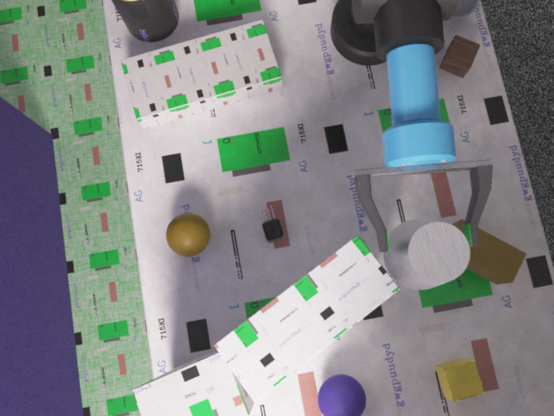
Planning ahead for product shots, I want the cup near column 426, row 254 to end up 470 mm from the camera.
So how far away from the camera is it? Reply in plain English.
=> About 417 mm from the camera.
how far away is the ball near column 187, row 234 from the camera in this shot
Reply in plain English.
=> About 645 mm from the camera.
